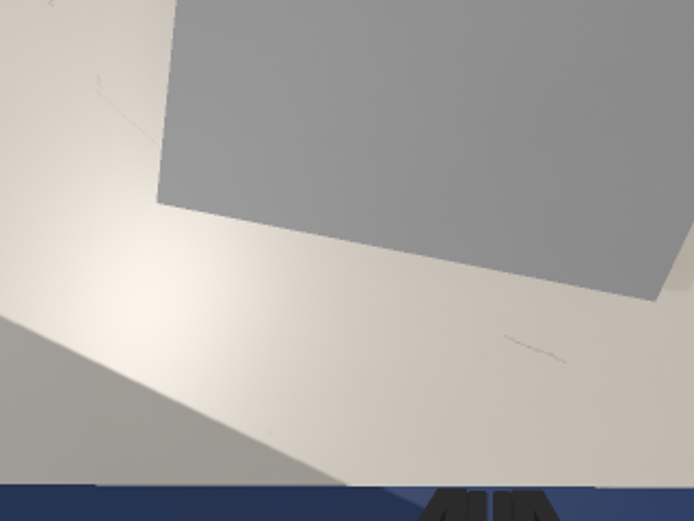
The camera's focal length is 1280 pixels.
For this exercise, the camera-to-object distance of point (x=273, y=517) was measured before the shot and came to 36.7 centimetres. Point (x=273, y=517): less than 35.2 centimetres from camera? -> No.
